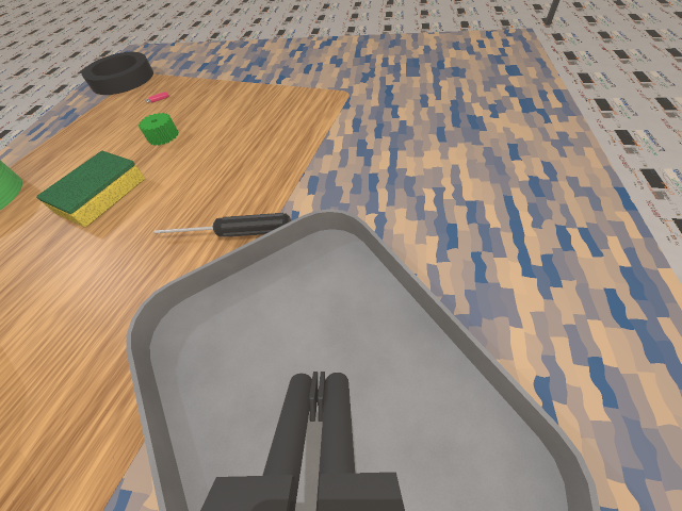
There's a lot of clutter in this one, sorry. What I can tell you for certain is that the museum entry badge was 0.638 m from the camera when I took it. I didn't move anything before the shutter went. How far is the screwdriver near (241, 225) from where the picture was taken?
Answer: 0.302 m
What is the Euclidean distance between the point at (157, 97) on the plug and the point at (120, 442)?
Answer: 0.492 m
